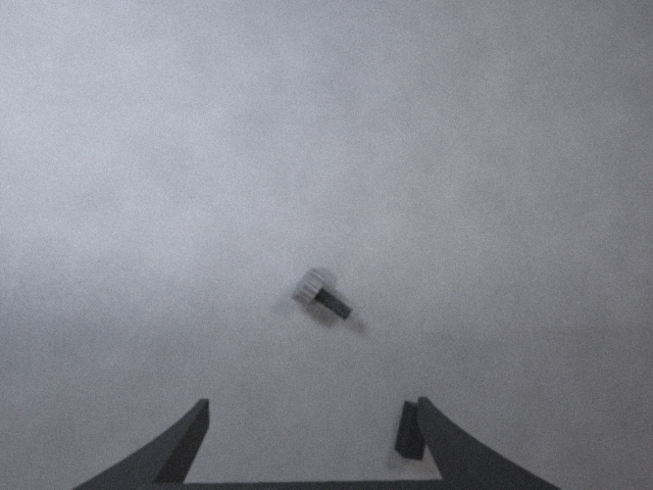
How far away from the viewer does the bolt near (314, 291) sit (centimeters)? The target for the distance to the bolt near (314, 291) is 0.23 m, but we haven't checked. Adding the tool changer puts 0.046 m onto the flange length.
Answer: It's roughly 40.3 cm from the lens.
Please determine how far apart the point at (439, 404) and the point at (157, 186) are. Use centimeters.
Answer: It's about 39.5 cm.
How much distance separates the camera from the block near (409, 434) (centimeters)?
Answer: 42.9 cm or so.
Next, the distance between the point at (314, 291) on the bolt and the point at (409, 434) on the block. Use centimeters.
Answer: Close to 18.7 cm.
